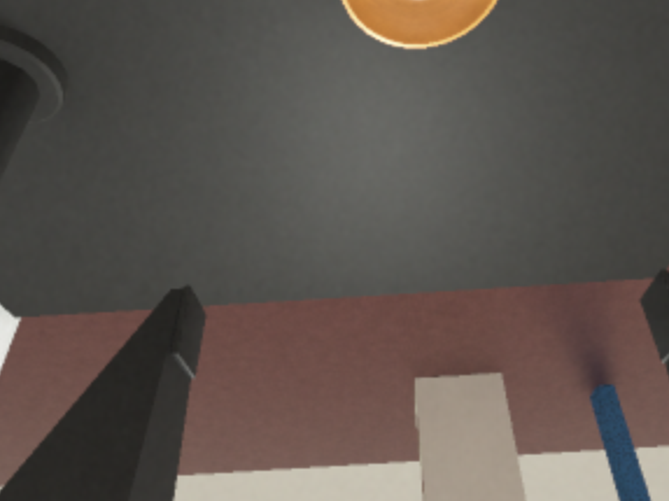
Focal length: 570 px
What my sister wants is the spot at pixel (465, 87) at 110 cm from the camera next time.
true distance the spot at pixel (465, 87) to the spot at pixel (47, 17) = 34.5 cm
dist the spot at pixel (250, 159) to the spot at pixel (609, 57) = 34.9 cm
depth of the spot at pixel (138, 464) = 10.1 cm
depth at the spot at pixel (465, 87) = 49.3 cm
